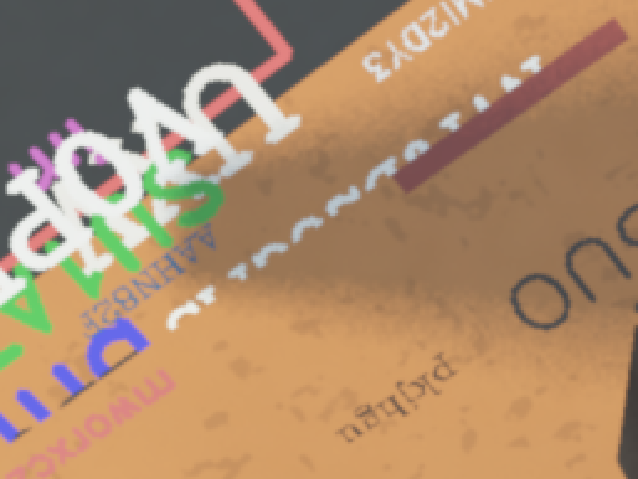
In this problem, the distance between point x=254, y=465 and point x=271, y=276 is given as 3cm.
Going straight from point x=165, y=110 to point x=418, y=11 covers 3cm.
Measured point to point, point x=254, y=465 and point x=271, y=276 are 3cm apart.
